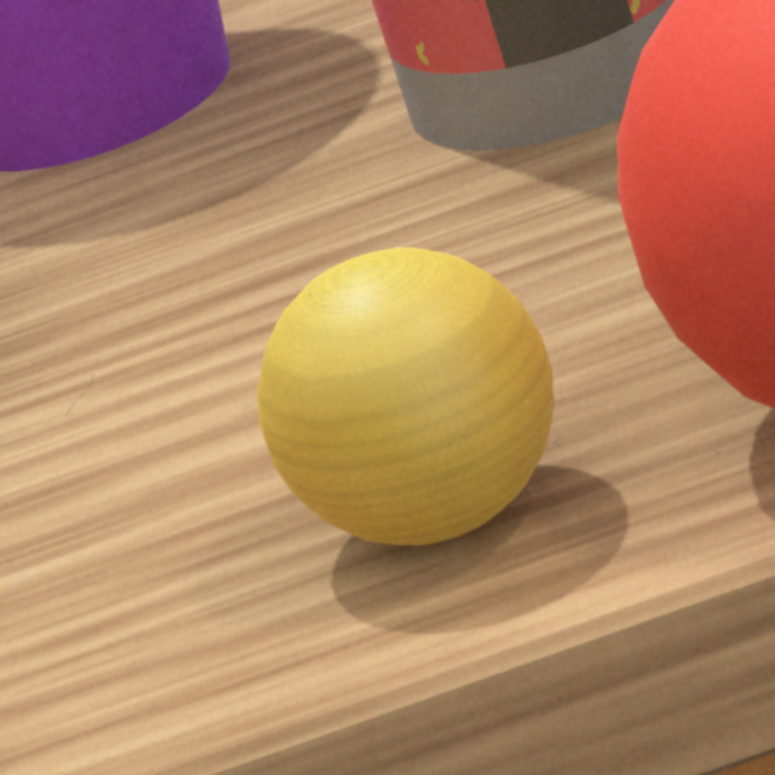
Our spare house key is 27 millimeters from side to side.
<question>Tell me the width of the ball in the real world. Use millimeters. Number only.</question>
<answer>42</answer>
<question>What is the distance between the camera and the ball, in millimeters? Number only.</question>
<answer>596</answer>
